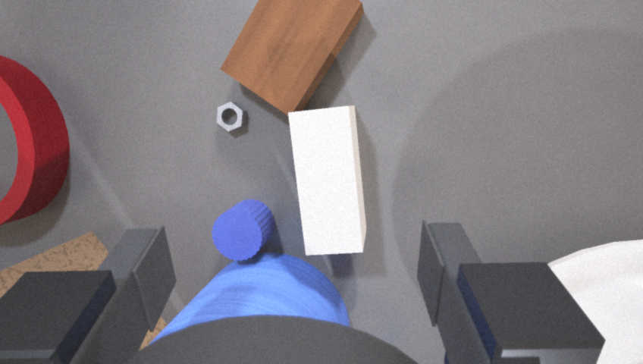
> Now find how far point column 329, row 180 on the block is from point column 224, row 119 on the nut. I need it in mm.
69 mm
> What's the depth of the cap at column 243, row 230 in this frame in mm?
199 mm
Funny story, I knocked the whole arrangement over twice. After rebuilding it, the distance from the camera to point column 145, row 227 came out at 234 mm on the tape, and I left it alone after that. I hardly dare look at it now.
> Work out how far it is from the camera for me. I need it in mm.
234 mm
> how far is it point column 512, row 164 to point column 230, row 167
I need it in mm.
140 mm
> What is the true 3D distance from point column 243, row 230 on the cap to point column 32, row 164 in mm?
113 mm
